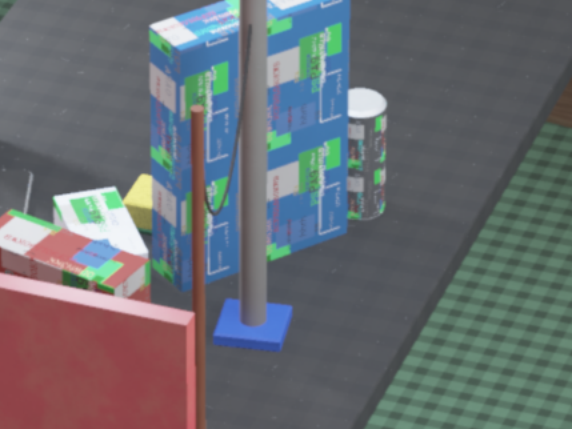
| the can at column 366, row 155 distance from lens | 5.34m |
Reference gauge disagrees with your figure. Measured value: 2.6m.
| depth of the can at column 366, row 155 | 2.6m |
